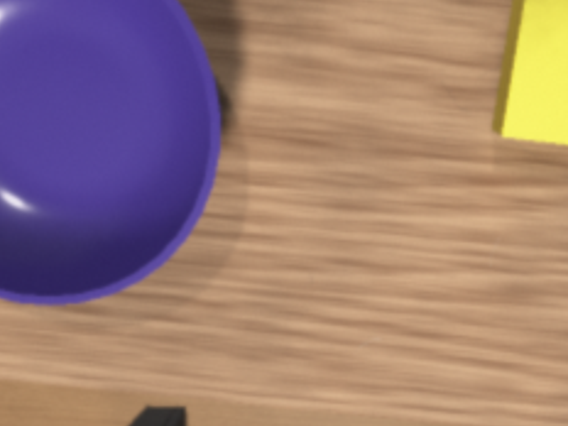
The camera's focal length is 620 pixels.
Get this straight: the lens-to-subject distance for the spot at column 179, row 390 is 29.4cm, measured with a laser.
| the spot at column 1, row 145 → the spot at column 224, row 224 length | 9.4cm |
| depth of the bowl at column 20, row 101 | 27cm |
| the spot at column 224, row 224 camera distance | 27.2cm |
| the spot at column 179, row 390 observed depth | 29.4cm |
